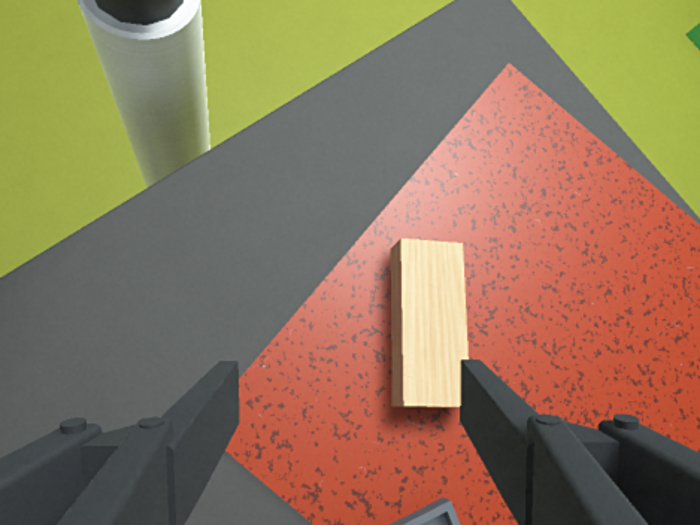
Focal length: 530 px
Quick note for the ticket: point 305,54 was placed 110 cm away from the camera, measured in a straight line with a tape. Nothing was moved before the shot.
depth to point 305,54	110 cm
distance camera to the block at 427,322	33.9 cm
